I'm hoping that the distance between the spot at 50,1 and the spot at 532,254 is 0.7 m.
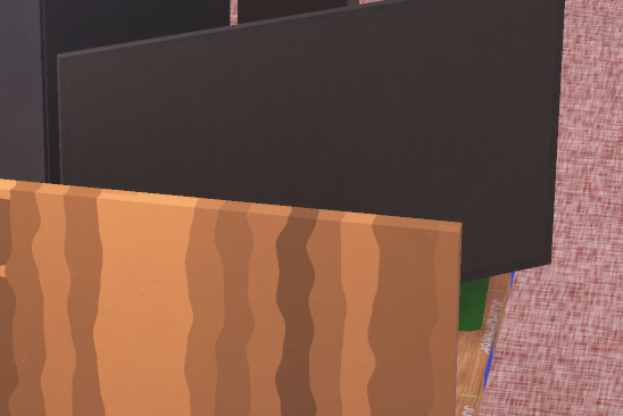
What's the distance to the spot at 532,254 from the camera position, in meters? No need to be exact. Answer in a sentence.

In camera coordinates, the spot at 532,254 has a depth of 3.2 m.

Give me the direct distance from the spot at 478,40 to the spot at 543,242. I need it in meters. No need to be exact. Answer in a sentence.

A straight line from the spot at 478,40 to the spot at 543,242 would be 0.3 m long.

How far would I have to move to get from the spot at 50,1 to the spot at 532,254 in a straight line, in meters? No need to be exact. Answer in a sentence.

The Euclidean distance from the spot at 50,1 to the spot at 532,254 measures 0.6 m.

